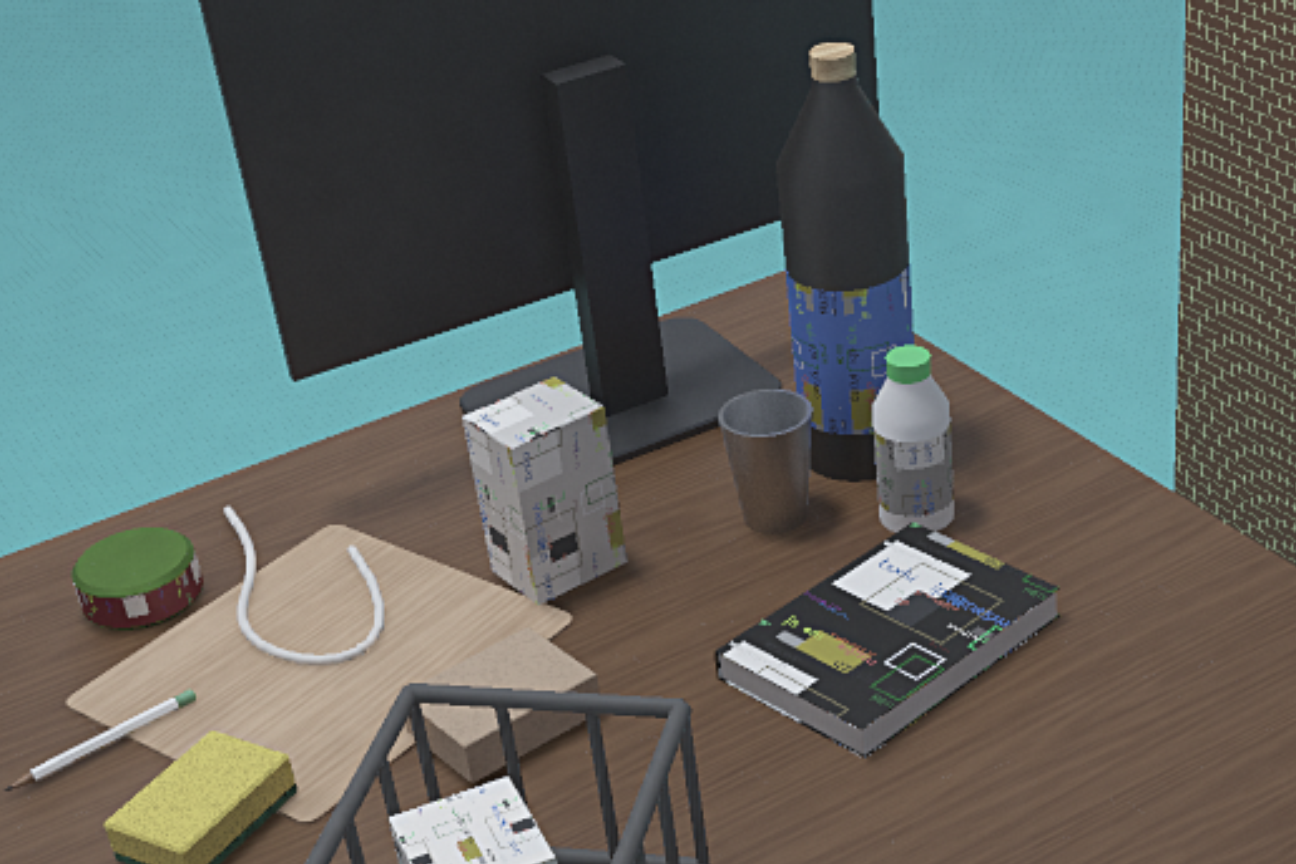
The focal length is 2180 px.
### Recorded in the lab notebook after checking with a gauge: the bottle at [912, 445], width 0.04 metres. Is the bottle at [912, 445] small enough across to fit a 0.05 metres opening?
Yes.

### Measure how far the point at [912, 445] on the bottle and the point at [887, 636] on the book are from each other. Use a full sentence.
The Euclidean distance from the point at [912, 445] on the bottle to the point at [887, 636] on the book measures 0.12 metres.

